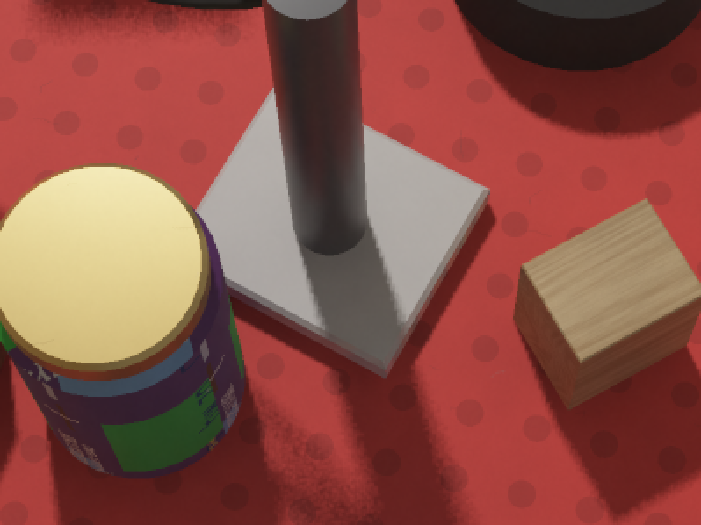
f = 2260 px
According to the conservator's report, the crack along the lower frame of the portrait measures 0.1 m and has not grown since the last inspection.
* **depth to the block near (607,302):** 0.776 m
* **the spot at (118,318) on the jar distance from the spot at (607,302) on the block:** 0.176 m
